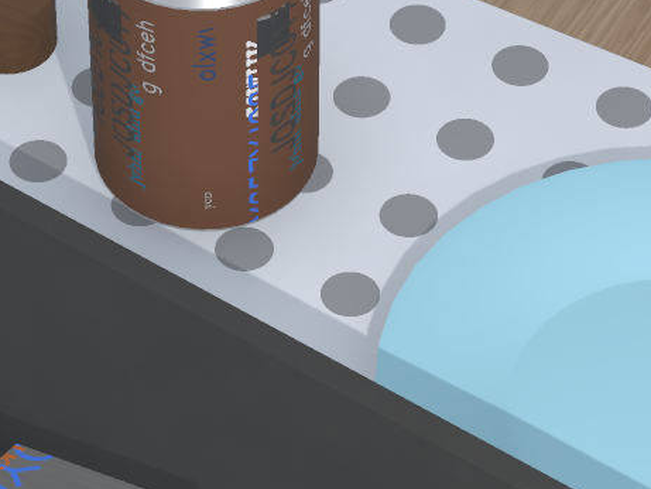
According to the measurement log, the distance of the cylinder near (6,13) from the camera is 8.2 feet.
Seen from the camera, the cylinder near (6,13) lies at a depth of 8.2 feet.
